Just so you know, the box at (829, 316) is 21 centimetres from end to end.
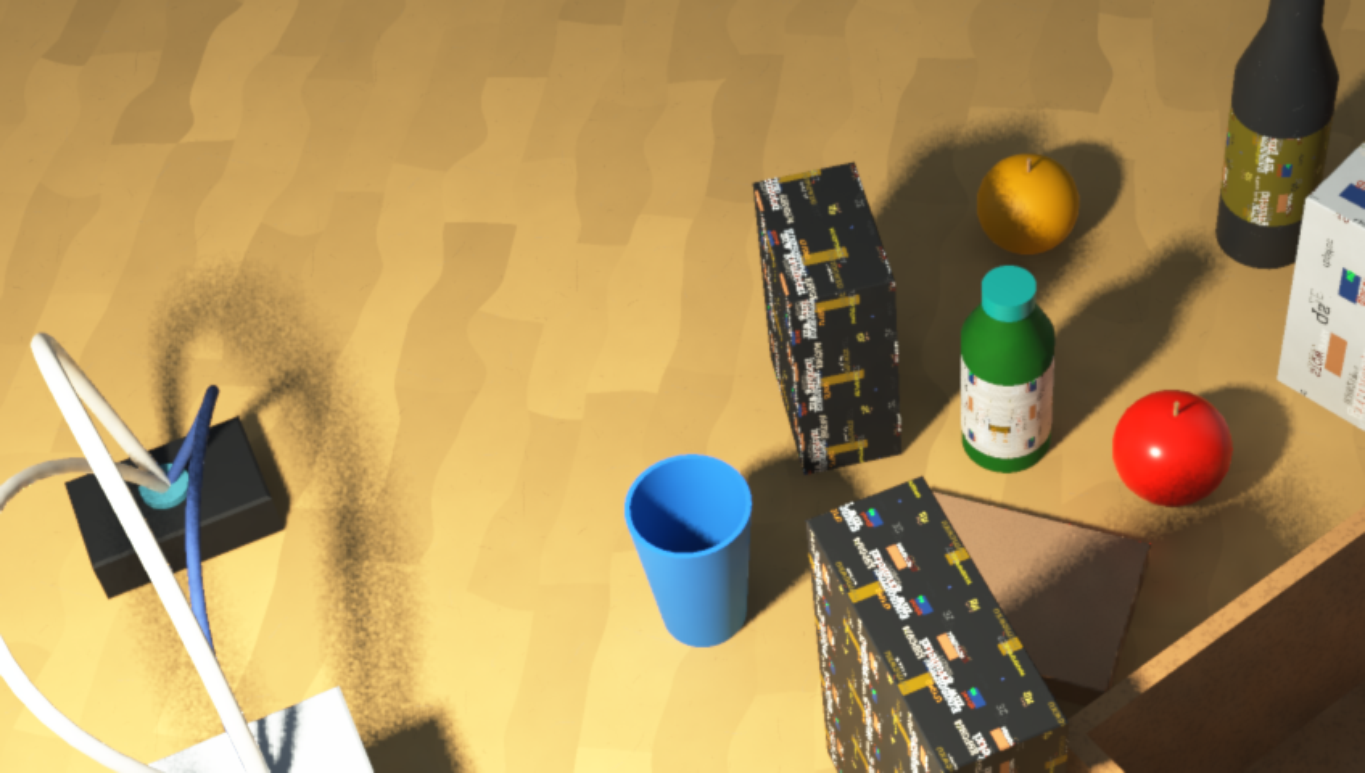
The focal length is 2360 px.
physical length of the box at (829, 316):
21 centimetres
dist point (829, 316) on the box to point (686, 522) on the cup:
17 centimetres
